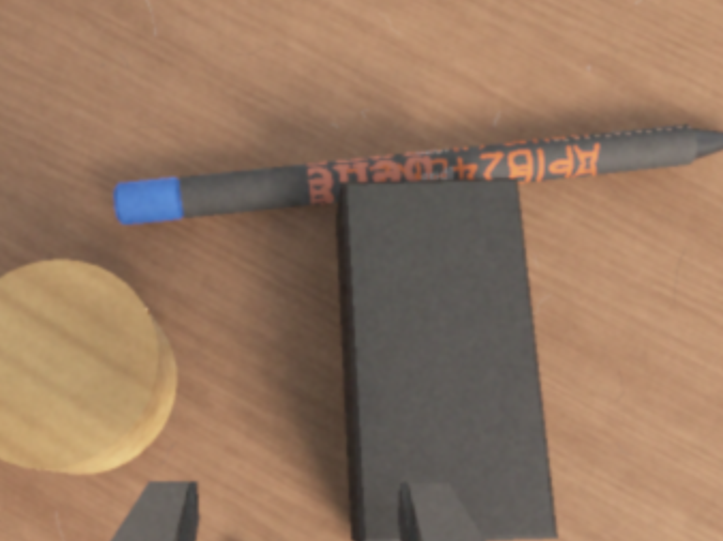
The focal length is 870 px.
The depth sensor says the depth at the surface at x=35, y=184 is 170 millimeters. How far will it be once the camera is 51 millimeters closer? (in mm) 119 millimeters
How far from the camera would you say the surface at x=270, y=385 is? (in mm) 164 millimeters
